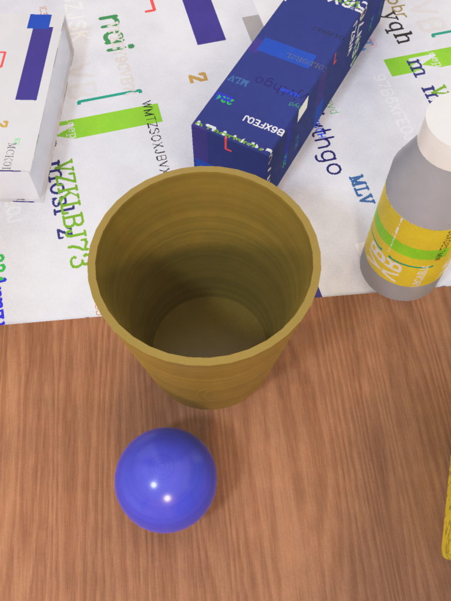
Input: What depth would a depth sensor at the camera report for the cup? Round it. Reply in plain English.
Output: Around 32 centimeters.
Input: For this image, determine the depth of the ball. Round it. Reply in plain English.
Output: The depth is 25 centimeters.
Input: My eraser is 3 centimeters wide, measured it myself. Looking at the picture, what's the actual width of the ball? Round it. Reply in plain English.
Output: About 4 centimeters.
